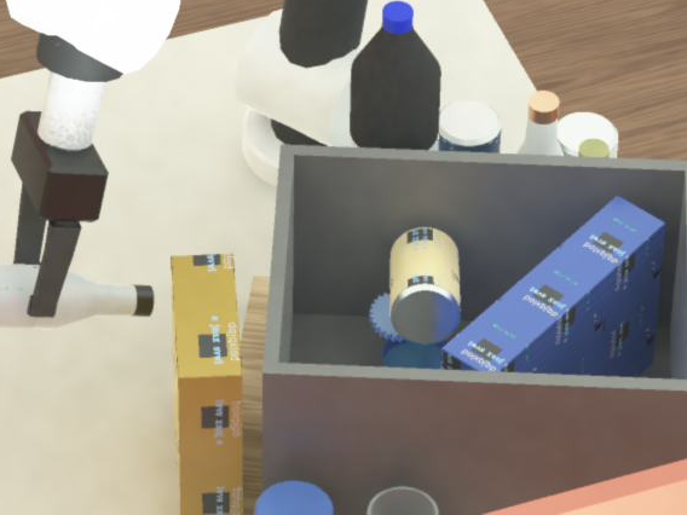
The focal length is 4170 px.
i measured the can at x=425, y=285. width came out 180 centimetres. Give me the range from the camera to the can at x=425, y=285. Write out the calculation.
180 centimetres can't be right, so I'll go by the picture.
Actual size: about 6.4 cm
Edges: (391, 286), (459, 286)
Size in the image = 459 - 391 = 68 px
Depth = focal length * actual size / size in the image = 4170 * 6.4 / 68 = 392.5 cm
